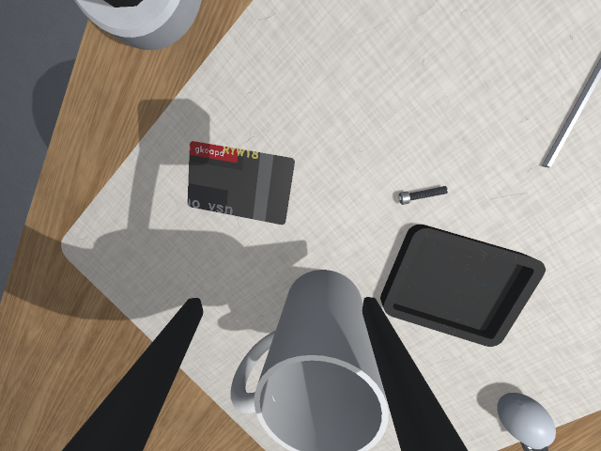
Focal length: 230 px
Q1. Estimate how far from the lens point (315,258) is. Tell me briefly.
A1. The camera is 19.5 cm from point (315,258).

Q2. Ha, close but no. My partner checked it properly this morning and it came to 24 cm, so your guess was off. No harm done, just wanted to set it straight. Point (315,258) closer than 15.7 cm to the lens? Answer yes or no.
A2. No.

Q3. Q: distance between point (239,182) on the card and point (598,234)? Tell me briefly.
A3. 32.7 cm

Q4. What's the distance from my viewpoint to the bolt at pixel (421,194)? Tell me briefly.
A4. It's 20.4 cm away.

